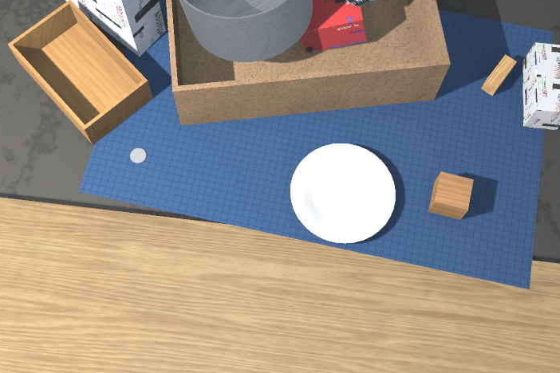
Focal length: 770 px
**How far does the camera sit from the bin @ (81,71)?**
That's 121.9cm.

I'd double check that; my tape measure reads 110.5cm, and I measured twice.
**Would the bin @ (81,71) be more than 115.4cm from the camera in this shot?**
No

